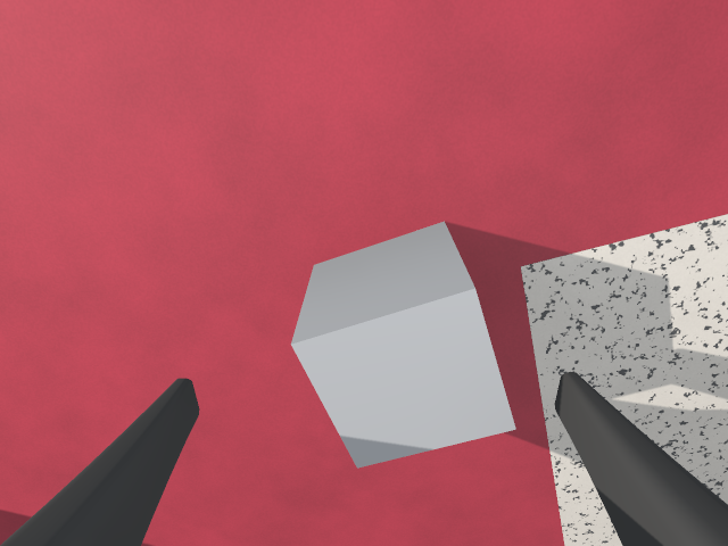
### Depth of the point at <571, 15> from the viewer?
roughly 4.3 inches

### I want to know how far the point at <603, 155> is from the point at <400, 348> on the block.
roughly 3.3 inches

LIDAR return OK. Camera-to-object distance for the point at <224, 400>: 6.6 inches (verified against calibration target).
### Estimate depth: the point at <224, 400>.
6.6 inches

